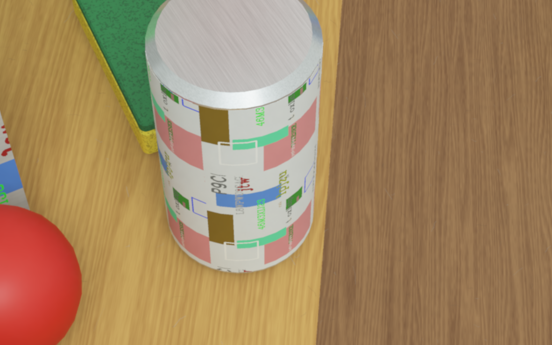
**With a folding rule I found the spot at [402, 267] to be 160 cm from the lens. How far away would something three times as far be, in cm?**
480 cm

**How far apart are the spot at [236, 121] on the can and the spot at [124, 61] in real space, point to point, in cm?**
16 cm

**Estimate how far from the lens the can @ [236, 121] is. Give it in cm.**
44 cm

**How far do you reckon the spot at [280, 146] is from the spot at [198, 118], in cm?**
4 cm

